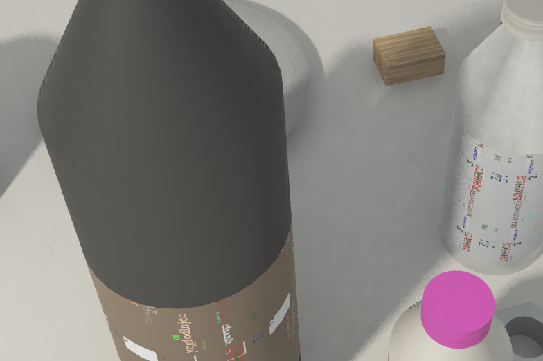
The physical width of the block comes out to 4.7 cm.
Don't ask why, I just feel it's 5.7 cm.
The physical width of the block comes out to 4.7 cm.
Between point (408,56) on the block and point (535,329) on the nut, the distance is 21.2 cm.
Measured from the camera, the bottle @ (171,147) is 32.3 cm away.
